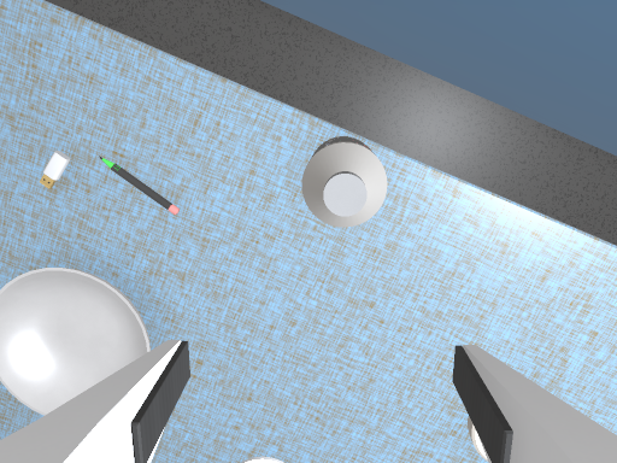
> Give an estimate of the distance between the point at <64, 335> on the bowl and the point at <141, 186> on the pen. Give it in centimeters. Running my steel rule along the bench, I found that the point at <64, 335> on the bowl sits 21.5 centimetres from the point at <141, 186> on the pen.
21.5
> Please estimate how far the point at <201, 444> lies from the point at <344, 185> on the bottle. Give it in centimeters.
42.6
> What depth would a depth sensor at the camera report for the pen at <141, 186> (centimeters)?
51.9
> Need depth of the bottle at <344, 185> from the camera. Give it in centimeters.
35.7
